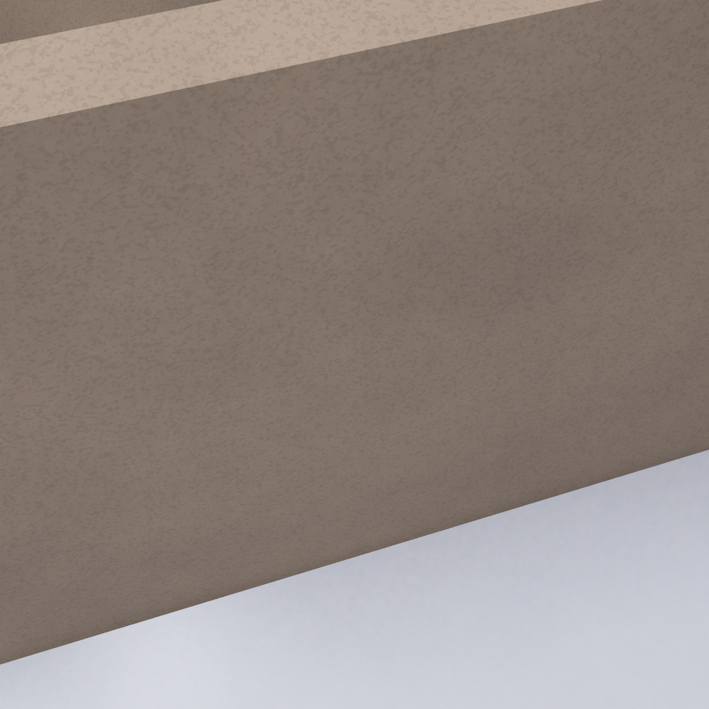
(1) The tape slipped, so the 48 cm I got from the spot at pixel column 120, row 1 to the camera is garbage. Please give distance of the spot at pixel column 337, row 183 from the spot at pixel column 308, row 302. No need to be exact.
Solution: The distance is about 3 cm.
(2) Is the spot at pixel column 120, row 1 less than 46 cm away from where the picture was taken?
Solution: yes
